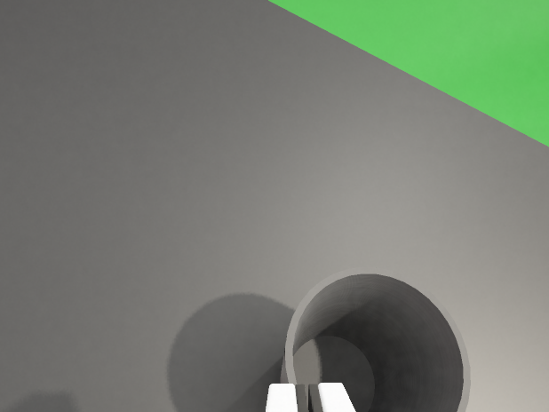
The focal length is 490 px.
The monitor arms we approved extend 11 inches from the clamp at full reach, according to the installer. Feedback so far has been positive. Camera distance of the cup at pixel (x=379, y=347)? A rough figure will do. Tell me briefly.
10 inches.
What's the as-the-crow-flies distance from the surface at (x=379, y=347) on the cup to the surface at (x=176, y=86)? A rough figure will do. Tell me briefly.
roughly 8 inches
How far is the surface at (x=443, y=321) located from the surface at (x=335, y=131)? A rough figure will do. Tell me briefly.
The distance is about 6 inches.
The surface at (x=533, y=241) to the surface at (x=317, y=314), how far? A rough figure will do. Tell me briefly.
Somewhere around 7 inches.
